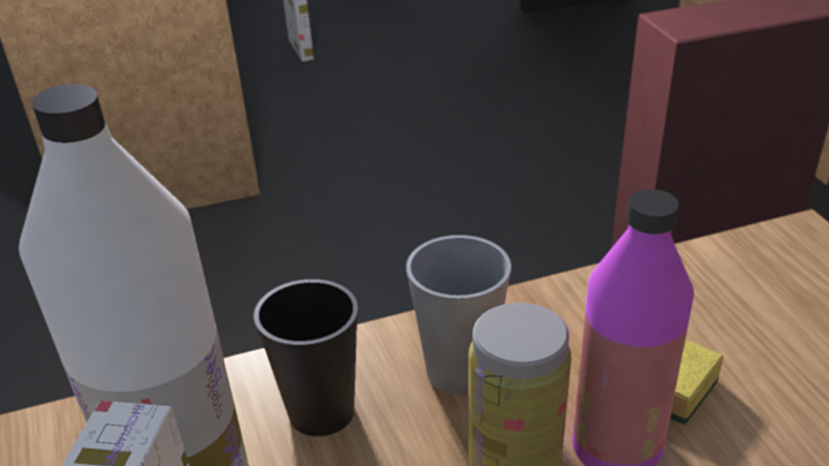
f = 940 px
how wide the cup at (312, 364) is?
Probably around 6.1 cm.

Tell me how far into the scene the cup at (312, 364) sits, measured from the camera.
65.6 cm.

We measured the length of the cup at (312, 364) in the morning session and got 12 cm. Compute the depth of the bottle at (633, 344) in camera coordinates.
62.7 cm.

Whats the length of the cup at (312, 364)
From what you told me, 12 cm.

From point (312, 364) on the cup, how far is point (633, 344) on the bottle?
23.1 cm

